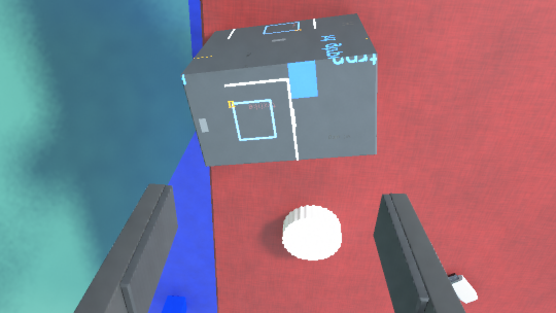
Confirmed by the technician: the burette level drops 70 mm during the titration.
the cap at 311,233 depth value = 297 mm.
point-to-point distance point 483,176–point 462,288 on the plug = 115 mm.
